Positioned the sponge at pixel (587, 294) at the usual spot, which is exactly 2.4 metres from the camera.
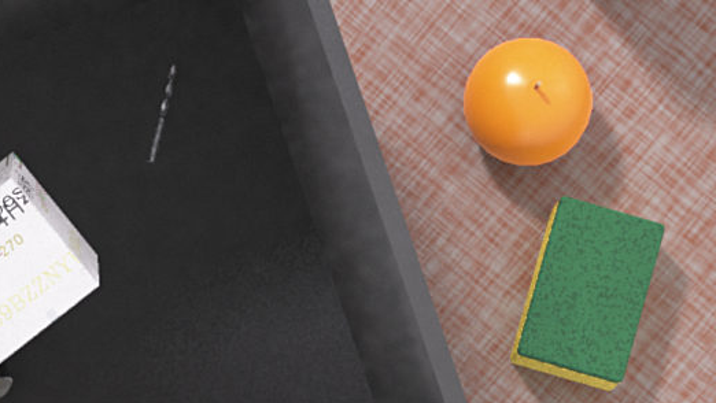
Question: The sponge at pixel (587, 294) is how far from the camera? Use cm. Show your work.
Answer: Distance = 240.0 cm (your figure)
No estimate is needed, so the answer is 240.0 cm.
